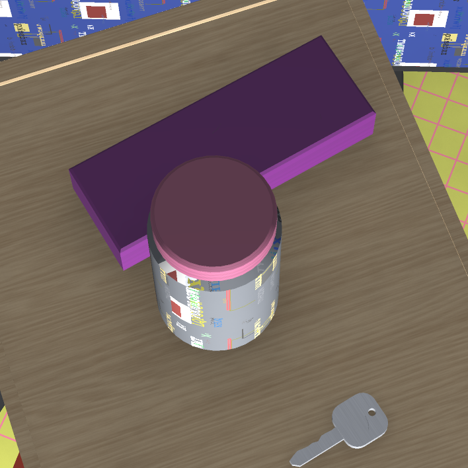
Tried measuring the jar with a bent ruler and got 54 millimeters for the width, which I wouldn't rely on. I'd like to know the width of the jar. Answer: Just about 60 millimeters.
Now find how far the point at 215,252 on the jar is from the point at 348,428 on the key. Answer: They're about 136 millimeters apart.
